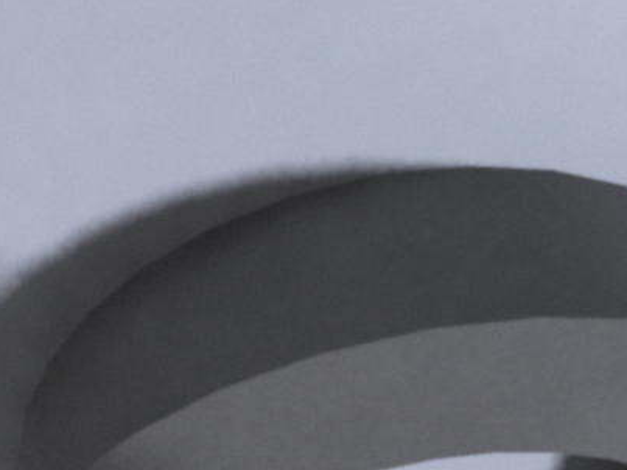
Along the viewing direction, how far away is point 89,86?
8.2 centimetres
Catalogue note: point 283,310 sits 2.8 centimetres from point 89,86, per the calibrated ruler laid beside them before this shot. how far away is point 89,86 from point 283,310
2.8 centimetres
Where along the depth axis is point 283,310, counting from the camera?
7.7 centimetres
